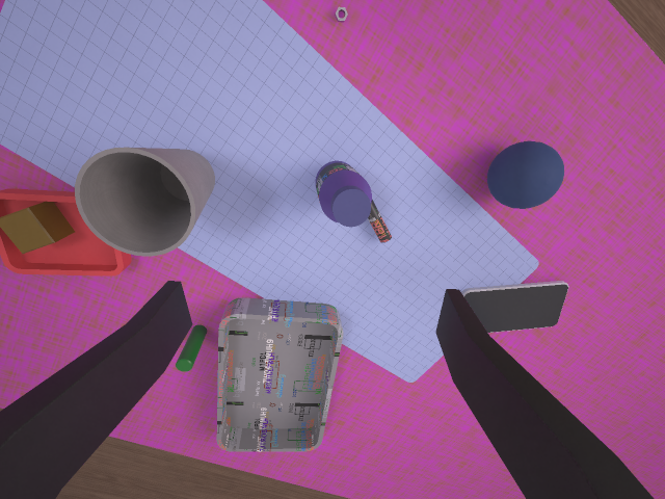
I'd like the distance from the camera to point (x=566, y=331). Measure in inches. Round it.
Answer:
About 18 inches.
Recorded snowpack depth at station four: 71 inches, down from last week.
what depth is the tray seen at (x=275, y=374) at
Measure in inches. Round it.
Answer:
About 17 inches.
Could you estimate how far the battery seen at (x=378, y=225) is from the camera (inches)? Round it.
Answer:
About 13 inches.
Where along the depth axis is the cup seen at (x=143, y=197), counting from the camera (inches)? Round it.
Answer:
About 11 inches.
